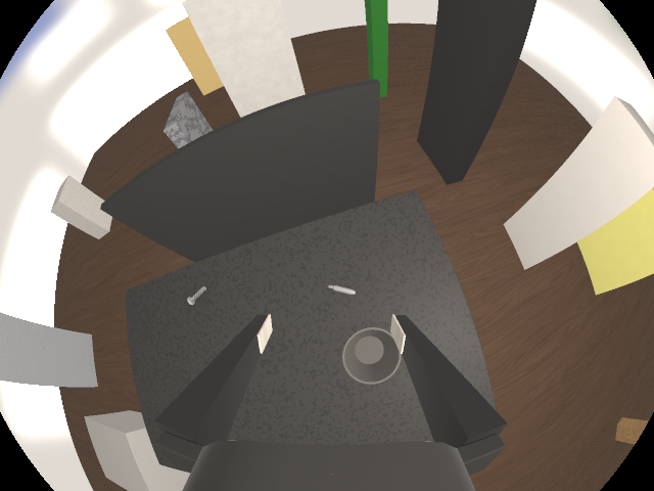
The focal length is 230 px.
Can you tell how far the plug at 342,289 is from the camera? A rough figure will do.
Roughly 0.41 m
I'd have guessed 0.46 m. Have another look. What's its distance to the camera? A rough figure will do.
Roughly 0.41 m
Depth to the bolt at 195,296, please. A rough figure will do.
Roughly 0.44 m
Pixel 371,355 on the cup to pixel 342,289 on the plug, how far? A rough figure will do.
Roughly 0.13 m
